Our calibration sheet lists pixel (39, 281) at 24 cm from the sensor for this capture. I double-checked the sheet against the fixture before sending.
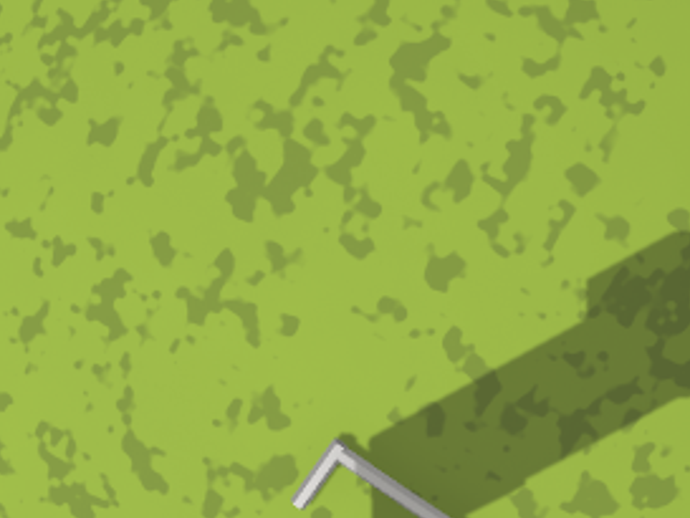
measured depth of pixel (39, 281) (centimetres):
24
